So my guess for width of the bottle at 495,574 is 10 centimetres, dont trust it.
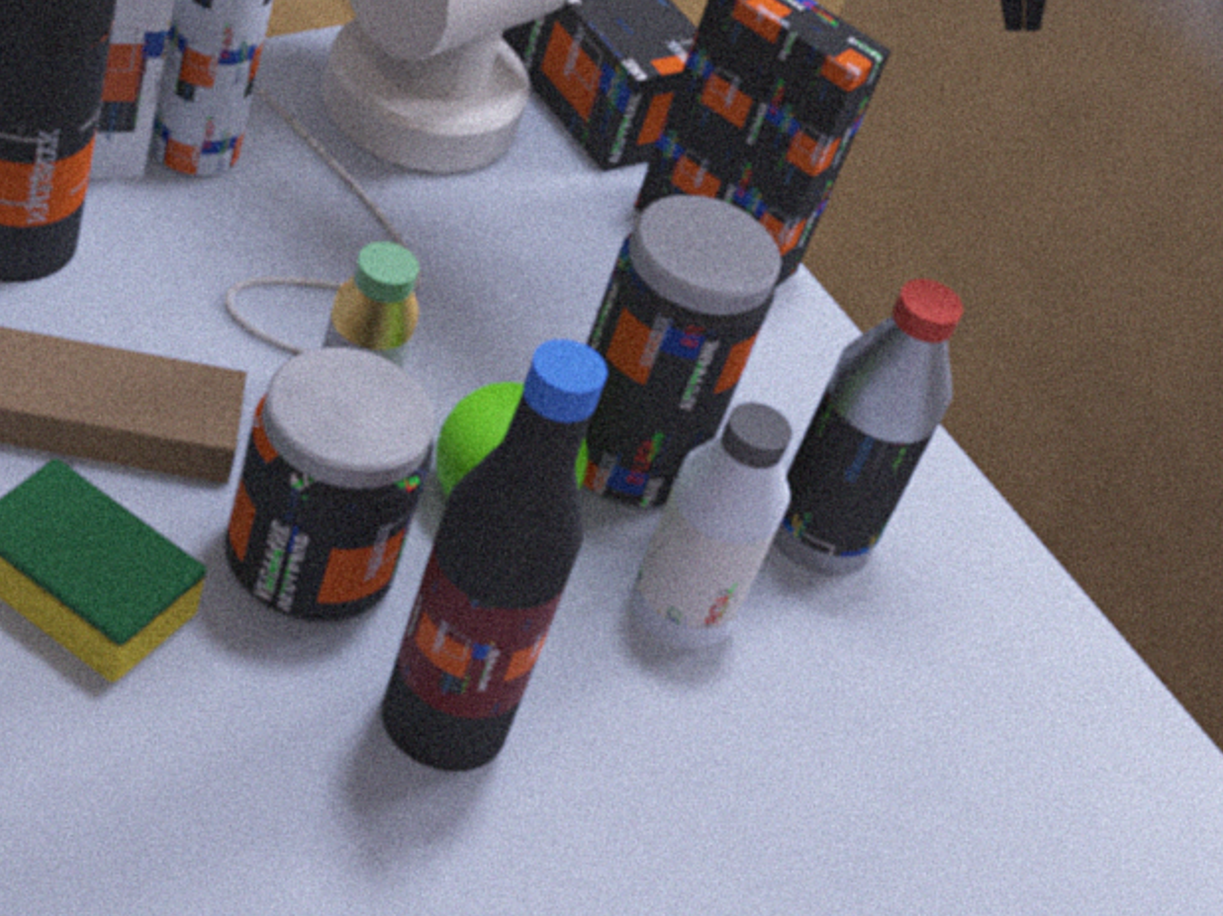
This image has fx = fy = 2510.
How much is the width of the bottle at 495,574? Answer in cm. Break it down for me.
Distance from the camera ≈ 105.0 cm
Edges: (436, 532), (569, 577)
Span in pixels = √((569 - 436)² + (577 - 532)²) = 140 px
Actual span = distance from the camera × span in pixels / focal length = 105.0 × 140 / 2510 = 5.9 cm
